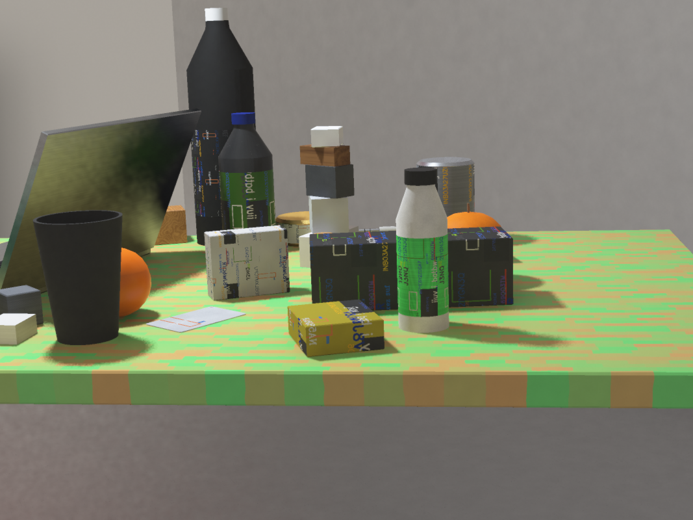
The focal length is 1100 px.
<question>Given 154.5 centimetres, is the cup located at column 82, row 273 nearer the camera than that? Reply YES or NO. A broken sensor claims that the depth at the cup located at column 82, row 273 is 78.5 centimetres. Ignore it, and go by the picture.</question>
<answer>YES</answer>
